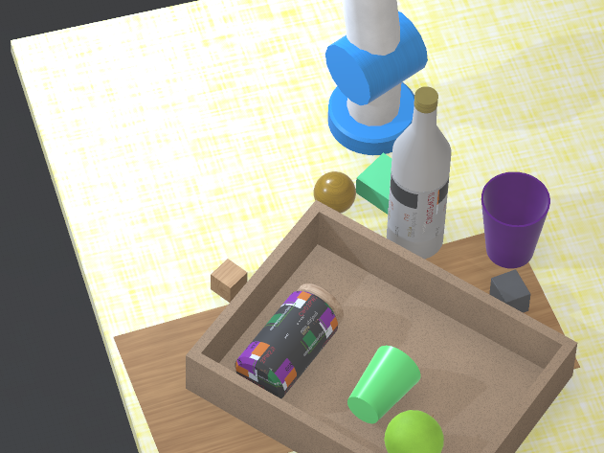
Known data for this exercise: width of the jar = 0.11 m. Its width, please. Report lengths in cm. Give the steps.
Real span = 11.0 cm (from the question)
Answer: 11.0 cm
